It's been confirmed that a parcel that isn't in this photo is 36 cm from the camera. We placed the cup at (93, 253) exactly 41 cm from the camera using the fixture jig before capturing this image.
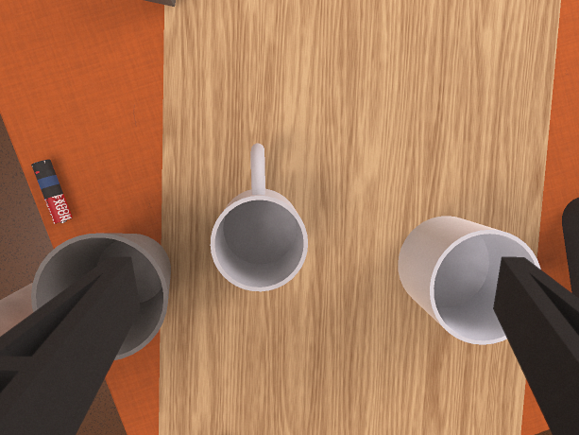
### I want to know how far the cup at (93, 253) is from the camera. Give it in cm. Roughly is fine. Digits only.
41

